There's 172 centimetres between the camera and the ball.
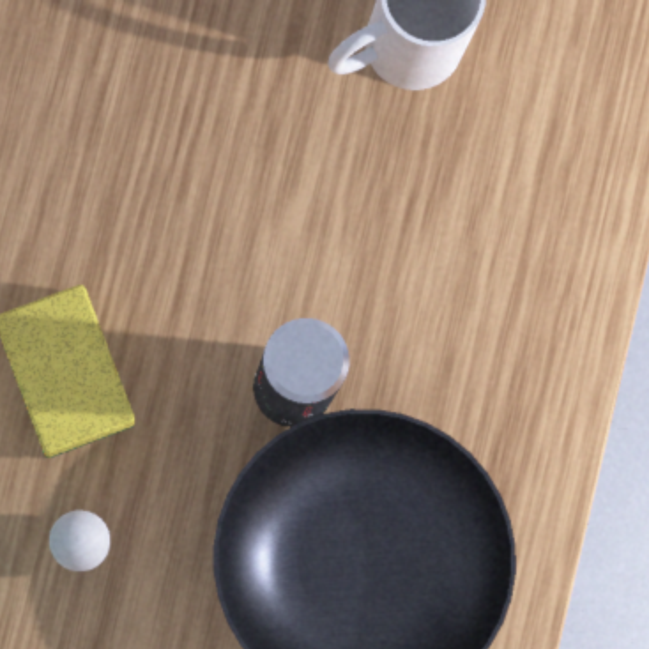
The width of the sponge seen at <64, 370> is 6 centimetres.
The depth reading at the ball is 172 centimetres.
